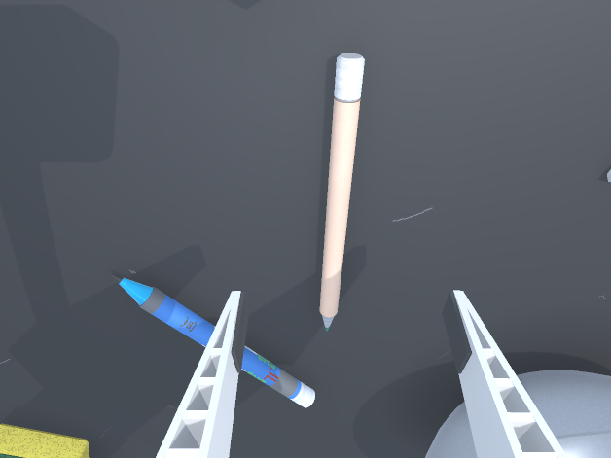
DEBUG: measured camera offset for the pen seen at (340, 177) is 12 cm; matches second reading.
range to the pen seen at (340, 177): 12 cm
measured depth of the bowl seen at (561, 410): 14 cm
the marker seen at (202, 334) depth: 16.7 cm
